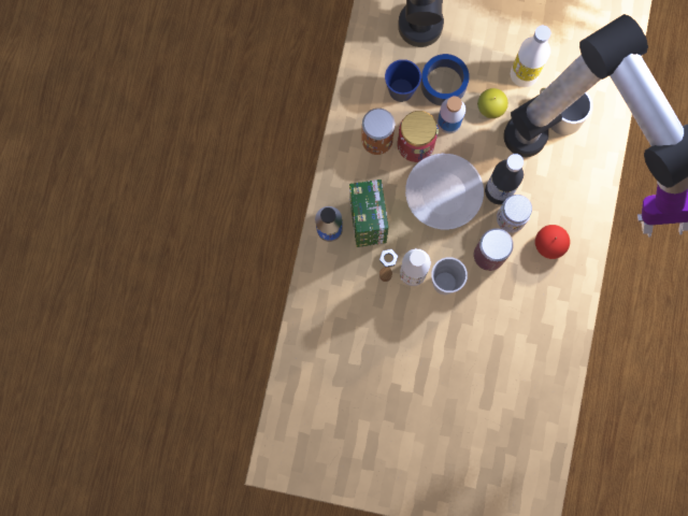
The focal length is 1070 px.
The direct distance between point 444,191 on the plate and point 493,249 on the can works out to 0.7 ft.
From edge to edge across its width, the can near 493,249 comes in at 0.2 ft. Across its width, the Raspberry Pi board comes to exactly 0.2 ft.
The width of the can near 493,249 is 0.2 ft.
